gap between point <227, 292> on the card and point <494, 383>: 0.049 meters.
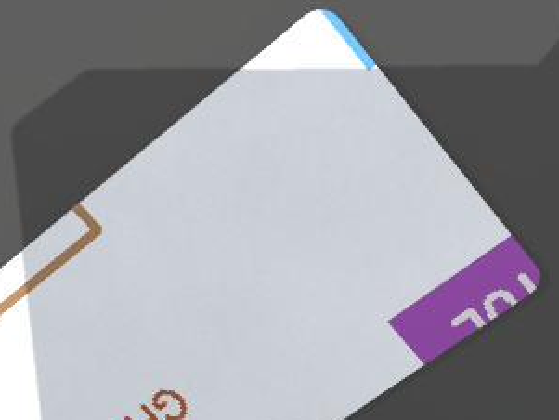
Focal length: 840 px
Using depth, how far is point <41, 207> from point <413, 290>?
0.063 meters
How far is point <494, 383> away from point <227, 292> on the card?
0.049 meters
